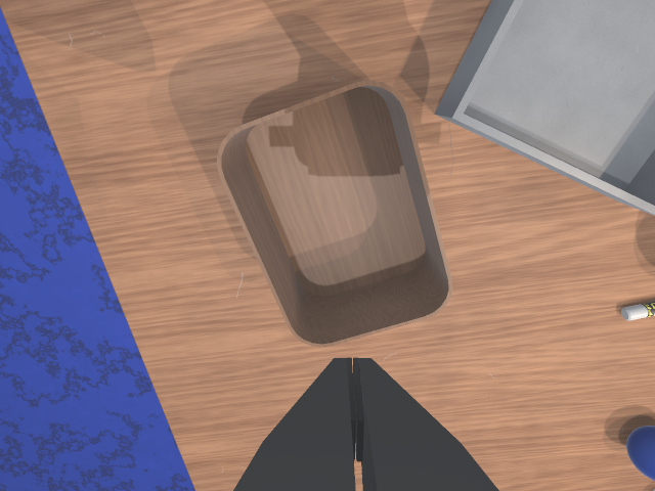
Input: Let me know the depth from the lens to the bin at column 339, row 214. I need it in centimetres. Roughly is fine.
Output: Depth: 26cm.
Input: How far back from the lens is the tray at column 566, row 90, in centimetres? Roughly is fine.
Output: It's 23cm away.
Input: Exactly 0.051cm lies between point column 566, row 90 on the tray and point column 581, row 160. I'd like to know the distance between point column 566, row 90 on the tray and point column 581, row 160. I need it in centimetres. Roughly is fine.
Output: It looks closer to 5cm, so I'd double-check that 0.051cm.
